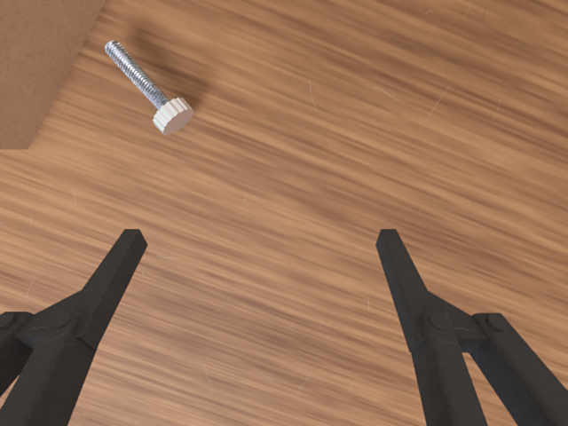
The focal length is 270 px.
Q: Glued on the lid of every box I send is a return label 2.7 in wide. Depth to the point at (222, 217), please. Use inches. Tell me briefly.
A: Estimated at 6.1 in.
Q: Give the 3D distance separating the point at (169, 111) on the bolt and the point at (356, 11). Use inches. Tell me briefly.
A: Around 4 in.
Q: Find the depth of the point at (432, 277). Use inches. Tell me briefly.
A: About 6.2 in.
